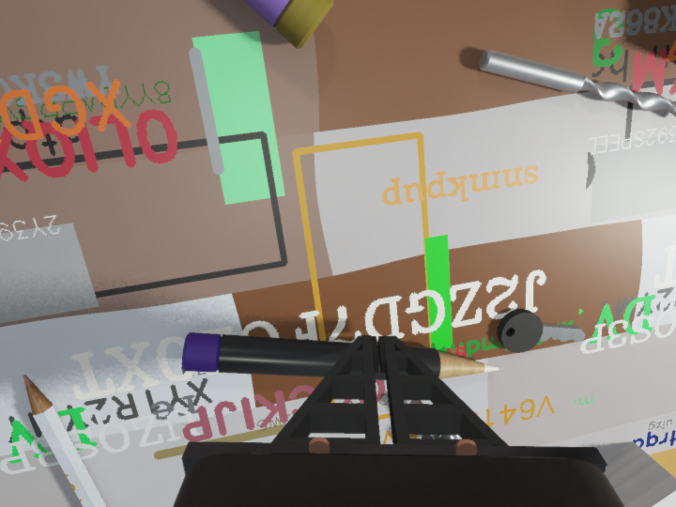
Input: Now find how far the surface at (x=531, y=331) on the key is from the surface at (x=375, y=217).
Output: 8.2 centimeters.
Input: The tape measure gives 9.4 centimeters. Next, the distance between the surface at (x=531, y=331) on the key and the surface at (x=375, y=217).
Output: 9.4 centimeters.
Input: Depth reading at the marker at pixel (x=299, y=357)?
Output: 17.7 centimeters.
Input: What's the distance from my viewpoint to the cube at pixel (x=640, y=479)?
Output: 22.6 centimeters.
